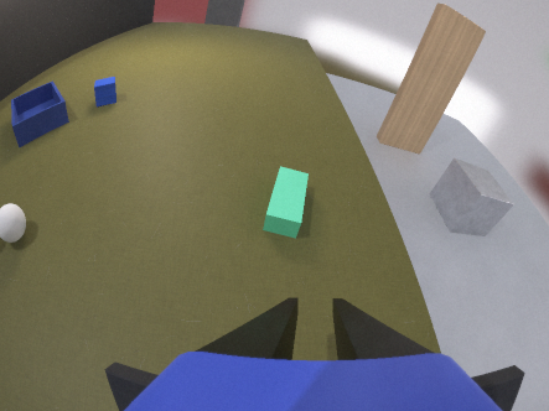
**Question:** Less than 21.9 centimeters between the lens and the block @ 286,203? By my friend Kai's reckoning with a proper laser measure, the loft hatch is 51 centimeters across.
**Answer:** no

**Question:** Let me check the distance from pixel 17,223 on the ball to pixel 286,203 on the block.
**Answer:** about 31.6 centimeters

